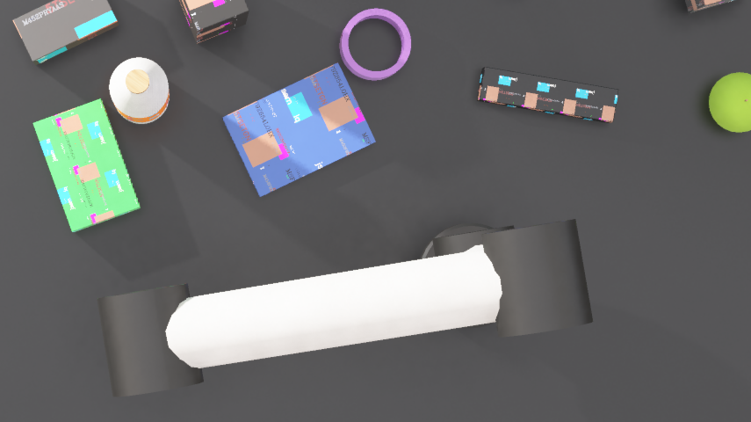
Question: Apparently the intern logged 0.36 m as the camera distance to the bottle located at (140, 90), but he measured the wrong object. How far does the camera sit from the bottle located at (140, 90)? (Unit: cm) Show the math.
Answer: True span: about 7.5 cm
Opposite edges: (110, 90), (169, 90)
Span in the image = 169 - 110 = 59 px
Focal length: about 2590 px
Distance from the camera = focal length * true span / span in the image = 2590 * 7.5 / 59 = 329.2 cm
